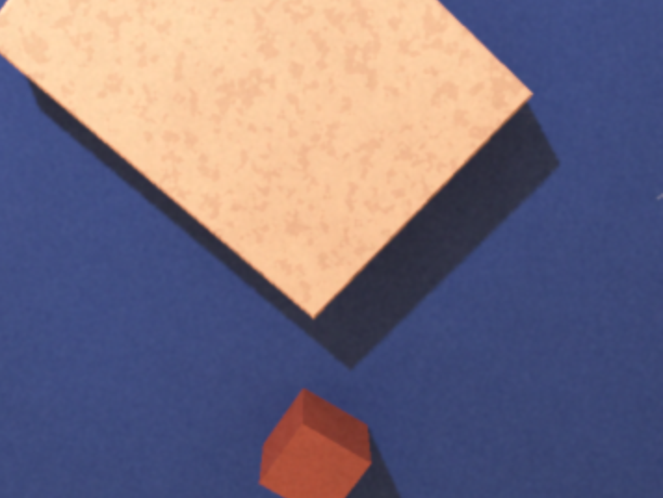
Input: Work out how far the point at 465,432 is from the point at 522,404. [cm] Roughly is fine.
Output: 2 centimetres
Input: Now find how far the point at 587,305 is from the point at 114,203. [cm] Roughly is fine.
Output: 13 centimetres
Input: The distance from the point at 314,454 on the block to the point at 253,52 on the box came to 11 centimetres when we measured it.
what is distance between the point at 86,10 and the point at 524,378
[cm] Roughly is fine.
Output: 16 centimetres
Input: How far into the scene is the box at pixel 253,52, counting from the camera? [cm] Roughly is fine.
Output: 23 centimetres
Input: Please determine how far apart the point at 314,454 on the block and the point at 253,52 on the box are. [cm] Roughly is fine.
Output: 11 centimetres
